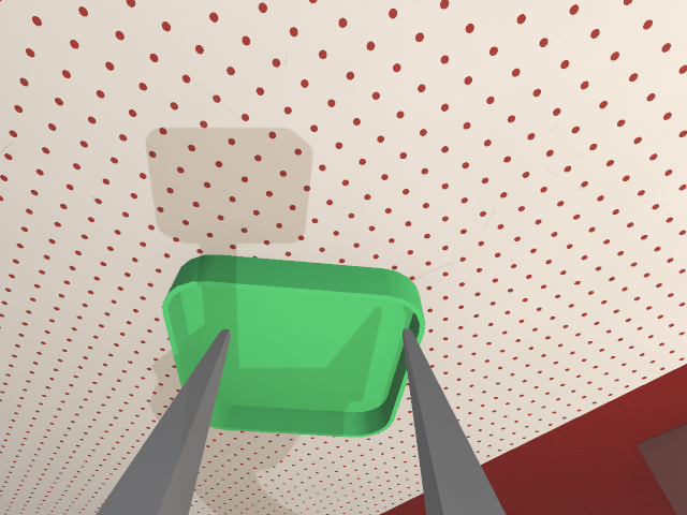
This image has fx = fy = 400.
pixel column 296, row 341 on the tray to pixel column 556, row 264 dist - 13.2 cm
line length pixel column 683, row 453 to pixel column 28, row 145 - 194.5 cm
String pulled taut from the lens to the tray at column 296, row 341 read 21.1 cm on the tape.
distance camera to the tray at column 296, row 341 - 21.1 cm
